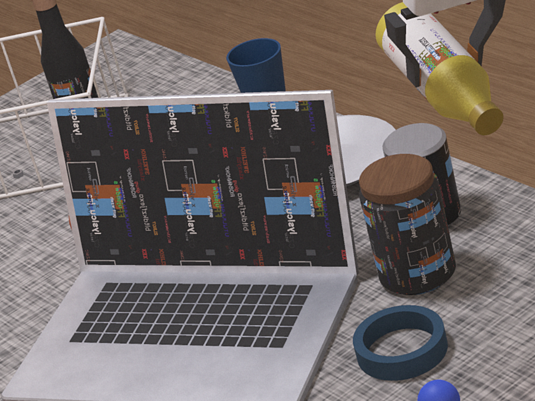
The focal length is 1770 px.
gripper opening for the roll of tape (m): 0.1
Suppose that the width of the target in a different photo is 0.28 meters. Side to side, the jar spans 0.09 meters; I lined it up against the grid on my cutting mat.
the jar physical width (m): 0.09
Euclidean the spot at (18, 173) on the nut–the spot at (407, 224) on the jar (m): 0.72
